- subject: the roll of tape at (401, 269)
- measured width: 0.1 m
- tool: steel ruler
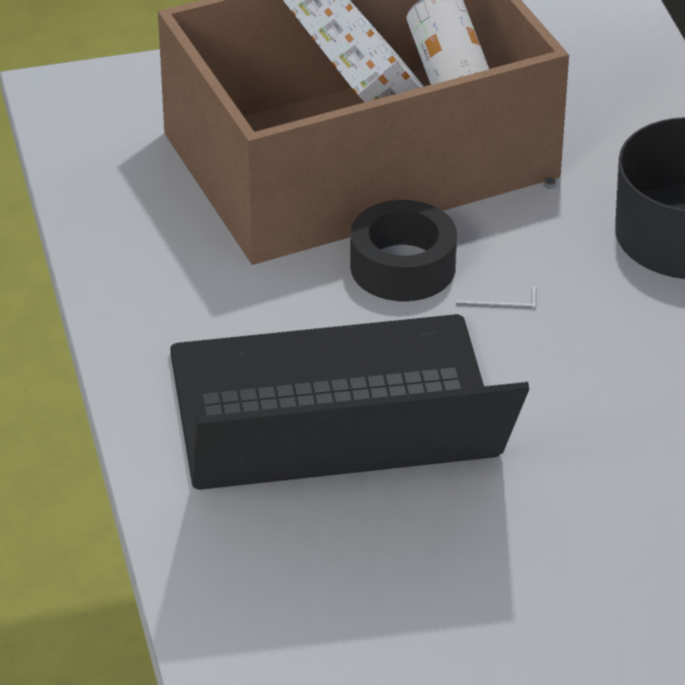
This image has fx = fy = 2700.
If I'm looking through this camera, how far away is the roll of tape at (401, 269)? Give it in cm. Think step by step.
Physical size = 10.0 cm (given)
Edge pixels: (350, 250), (456, 250)
Size in pixels = 456 - 350 = 106 px
Distance = focal length * physical size / size in pixels = 2700 * 10.0 / 106 = 254.7 cm
